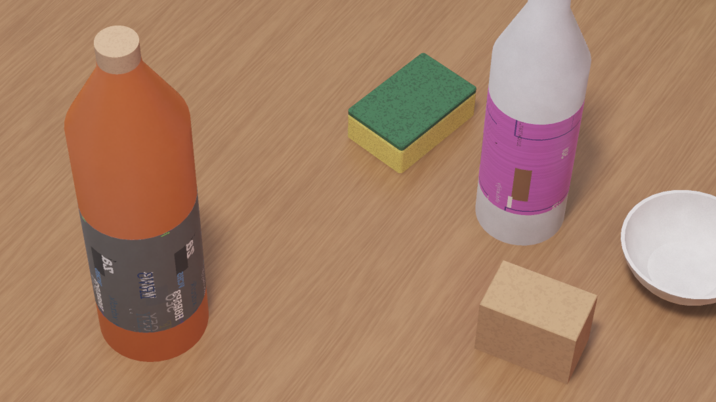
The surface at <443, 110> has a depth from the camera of 56.4 inches.
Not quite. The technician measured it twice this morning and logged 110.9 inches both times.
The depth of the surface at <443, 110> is 110.9 inches.
